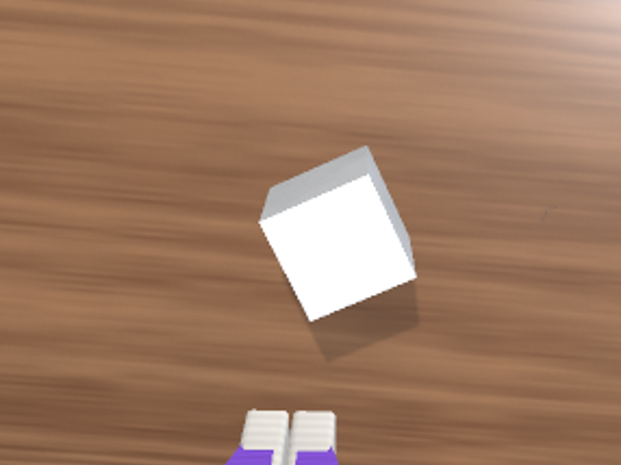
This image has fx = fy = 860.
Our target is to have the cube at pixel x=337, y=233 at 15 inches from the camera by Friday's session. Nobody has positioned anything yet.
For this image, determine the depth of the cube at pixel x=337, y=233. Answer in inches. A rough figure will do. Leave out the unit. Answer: 9
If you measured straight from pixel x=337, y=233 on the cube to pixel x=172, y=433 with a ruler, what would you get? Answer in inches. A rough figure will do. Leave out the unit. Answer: 4
